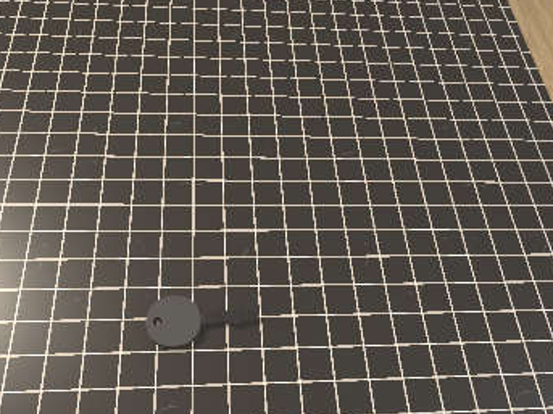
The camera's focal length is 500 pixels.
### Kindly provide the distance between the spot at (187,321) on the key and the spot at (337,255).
0.086 metres

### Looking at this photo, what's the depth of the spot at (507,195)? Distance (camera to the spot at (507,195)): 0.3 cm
Roughly 0.298 metres. The 0.3 cm figure must have the wrong number or unit.

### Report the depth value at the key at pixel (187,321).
0.228 metres

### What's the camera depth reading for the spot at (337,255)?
0.262 metres

